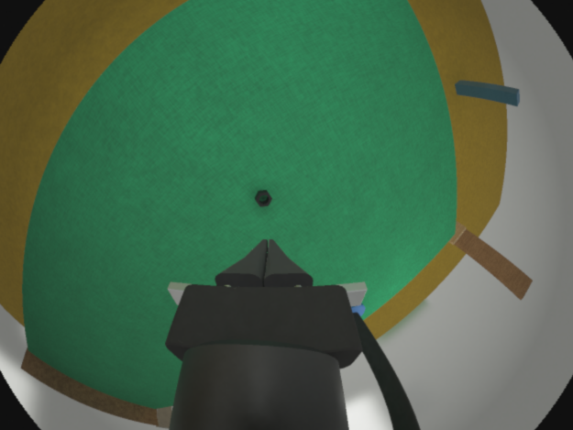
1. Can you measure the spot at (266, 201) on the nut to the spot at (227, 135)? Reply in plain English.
The distance from the spot at (266, 201) on the nut to the spot at (227, 135) is 9.9 cm.
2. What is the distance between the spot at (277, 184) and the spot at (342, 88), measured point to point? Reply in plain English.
Going straight from the spot at (277, 184) to the spot at (342, 88) covers 16 cm.
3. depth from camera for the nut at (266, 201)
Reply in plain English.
Measured from the camera, the nut at (266, 201) is 26.6 cm away.
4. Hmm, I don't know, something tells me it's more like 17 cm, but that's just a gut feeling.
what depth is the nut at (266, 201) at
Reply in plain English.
The camera is separated from the nut at (266, 201) by 26.6 cm.
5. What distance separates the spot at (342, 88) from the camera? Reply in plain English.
The spot at (342, 88) has a depth from the camera of 22.8 cm.
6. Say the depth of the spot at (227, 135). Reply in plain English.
In camera coordinates, the spot at (227, 135) has a depth of 21.7 cm.
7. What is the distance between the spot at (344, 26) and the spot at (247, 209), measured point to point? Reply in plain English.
Going straight from the spot at (344, 26) to the spot at (247, 209) covers 29.4 cm.
